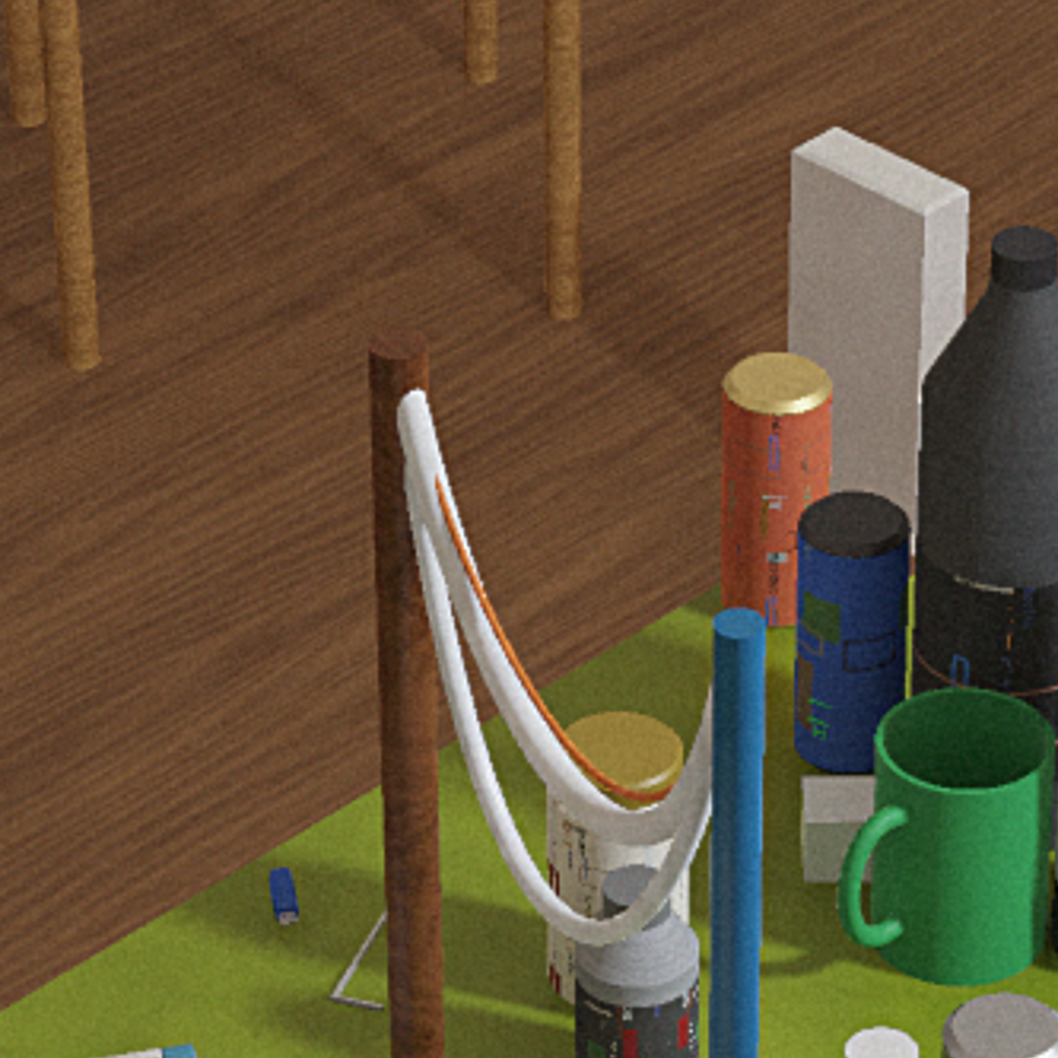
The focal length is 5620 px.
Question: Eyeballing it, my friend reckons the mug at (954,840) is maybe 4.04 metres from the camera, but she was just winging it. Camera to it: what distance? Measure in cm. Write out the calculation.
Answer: Physical size ≈ 9.0 cm
Edge pixels: (858, 831), (1048, 841)
Apparent size = √((1048 − 858)² + (841 − 831)²) = 190 px
Distance = focal length × physical size / apparent size = 5620 × 9.0 / 190 = 266.2 cm
